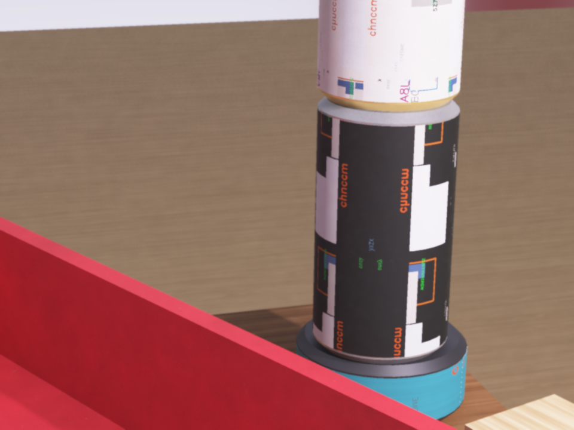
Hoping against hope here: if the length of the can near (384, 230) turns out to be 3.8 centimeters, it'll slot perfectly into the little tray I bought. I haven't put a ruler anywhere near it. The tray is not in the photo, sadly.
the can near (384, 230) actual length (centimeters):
12.1
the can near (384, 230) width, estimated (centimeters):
6.5
